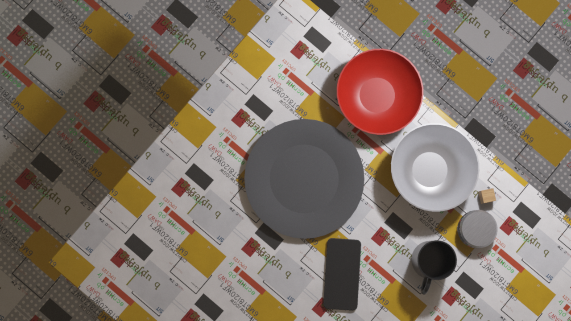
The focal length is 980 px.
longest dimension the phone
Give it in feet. 0.5ft
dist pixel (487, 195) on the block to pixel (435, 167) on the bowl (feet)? 0.4ft
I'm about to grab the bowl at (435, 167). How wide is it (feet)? 0.6ft
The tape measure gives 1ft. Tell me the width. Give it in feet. 1ft
